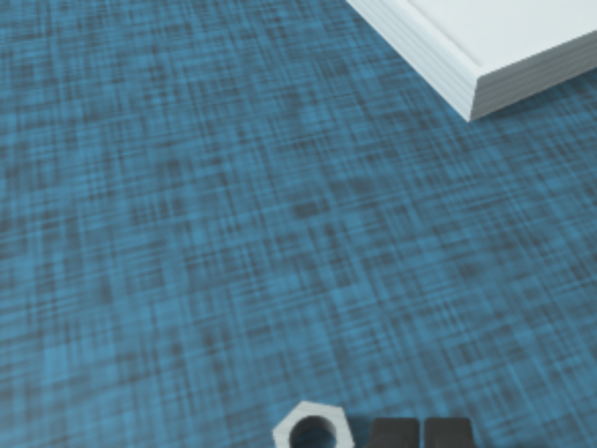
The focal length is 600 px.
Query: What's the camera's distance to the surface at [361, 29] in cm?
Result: 23.6 cm
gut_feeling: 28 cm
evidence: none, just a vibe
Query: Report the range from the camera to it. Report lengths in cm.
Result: 23.6 cm
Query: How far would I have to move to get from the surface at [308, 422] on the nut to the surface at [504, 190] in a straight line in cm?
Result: 9.5 cm
